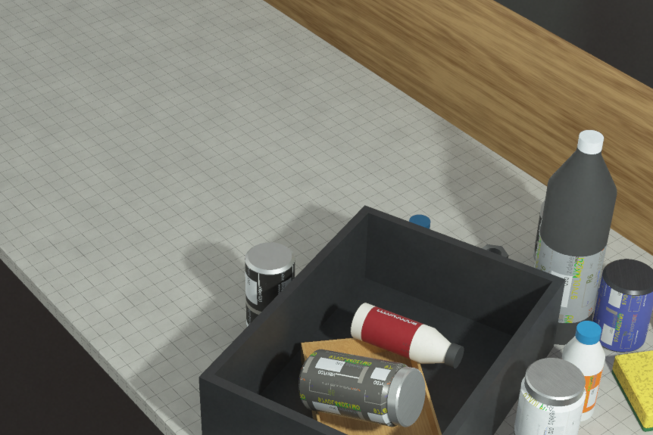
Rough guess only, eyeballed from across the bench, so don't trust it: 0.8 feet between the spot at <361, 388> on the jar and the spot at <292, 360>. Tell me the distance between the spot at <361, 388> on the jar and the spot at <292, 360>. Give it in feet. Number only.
0.7
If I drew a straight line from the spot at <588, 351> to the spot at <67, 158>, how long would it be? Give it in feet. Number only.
3
